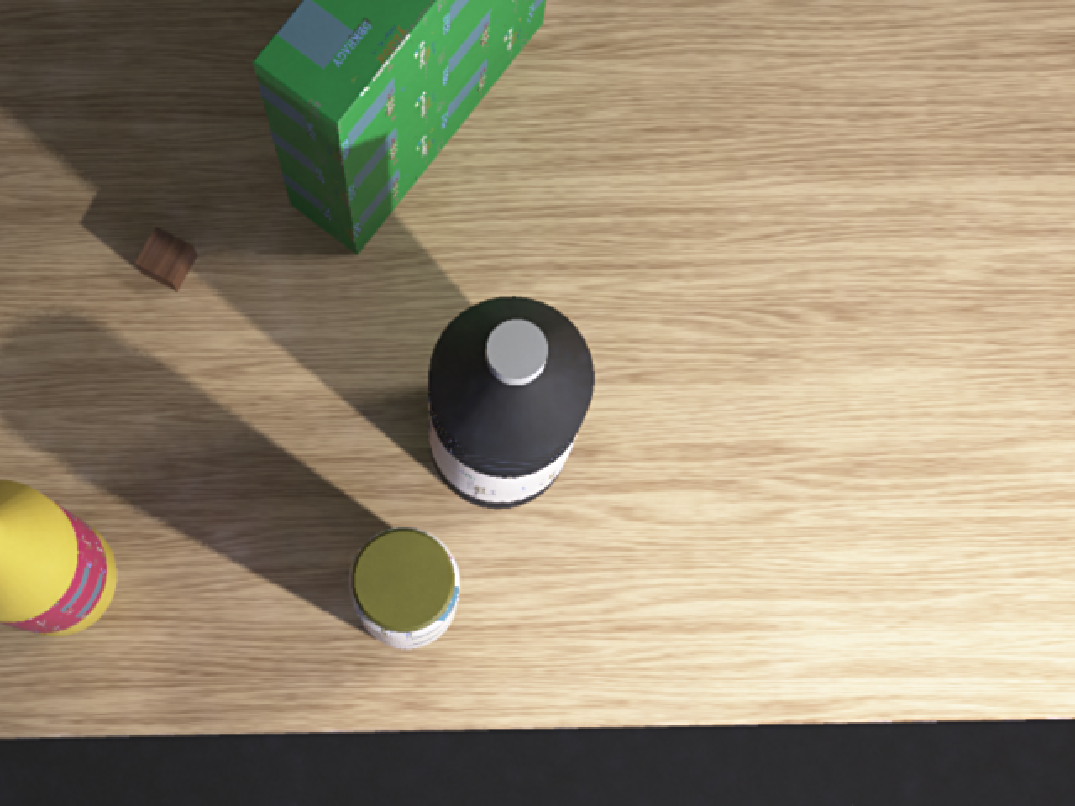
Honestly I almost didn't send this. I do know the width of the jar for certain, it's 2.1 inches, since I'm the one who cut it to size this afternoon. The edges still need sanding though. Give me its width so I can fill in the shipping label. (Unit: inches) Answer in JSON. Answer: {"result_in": 2.1}
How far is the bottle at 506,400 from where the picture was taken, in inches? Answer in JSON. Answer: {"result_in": 37.2}
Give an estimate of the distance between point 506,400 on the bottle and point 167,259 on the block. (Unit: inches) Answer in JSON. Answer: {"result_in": 12}
